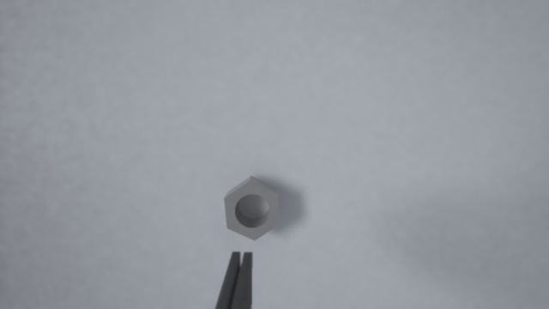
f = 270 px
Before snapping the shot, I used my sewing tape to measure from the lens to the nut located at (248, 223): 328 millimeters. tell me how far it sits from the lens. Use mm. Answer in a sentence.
The distance between the lens and the nut located at (248, 223) is 328 millimeters.
